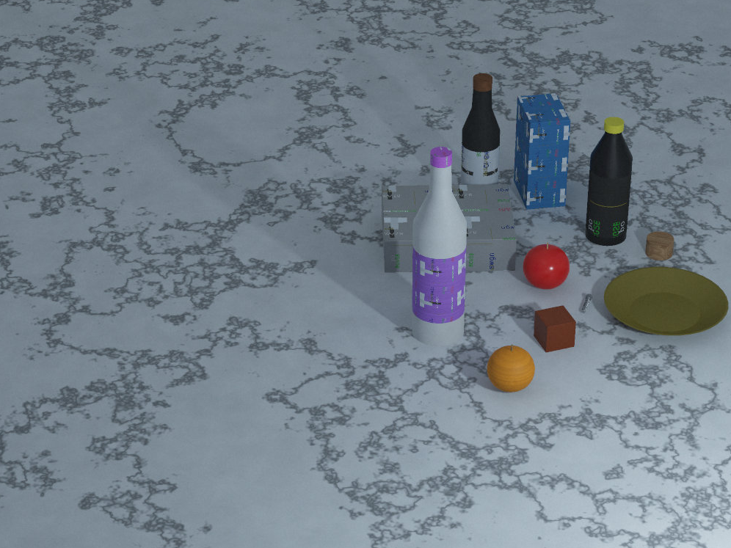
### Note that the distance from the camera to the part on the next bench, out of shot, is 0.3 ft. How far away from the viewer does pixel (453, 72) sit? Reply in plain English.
Looks like 11.5 ft.

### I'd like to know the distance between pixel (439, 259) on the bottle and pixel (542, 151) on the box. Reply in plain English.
Around 1.4 ft.

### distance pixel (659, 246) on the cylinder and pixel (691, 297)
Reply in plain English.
Around 0.4 ft.

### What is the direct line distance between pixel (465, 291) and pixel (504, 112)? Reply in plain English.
Approximately 1.9 ft.

